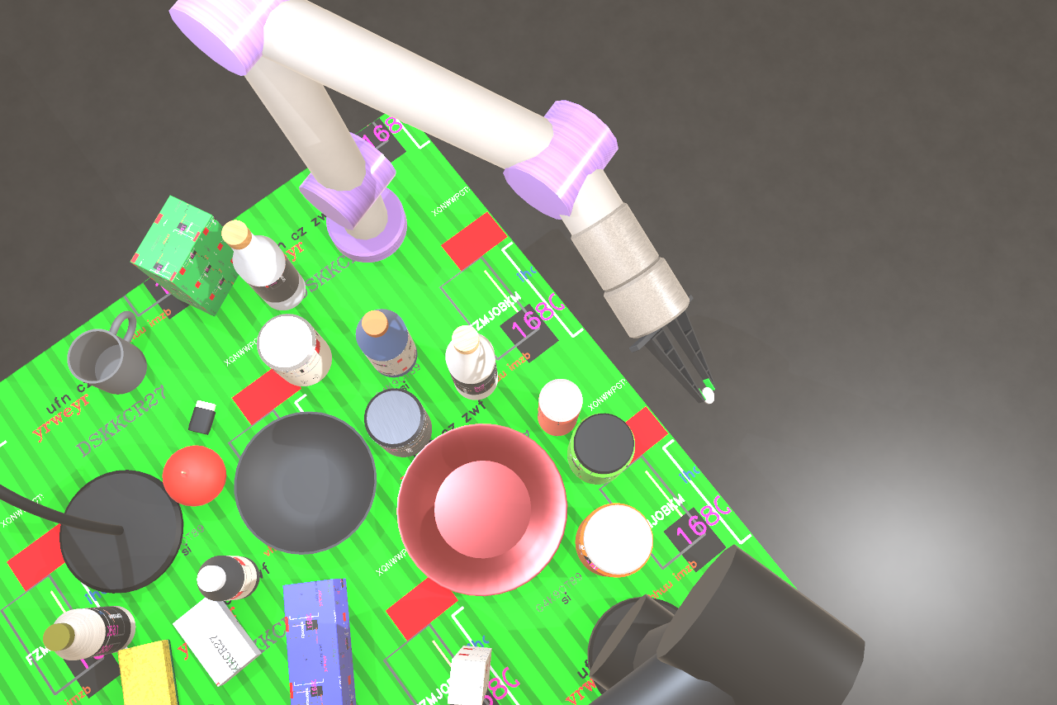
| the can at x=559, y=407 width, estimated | 5.2 cm |
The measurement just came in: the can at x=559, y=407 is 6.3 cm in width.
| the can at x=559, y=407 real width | 6.3 cm |
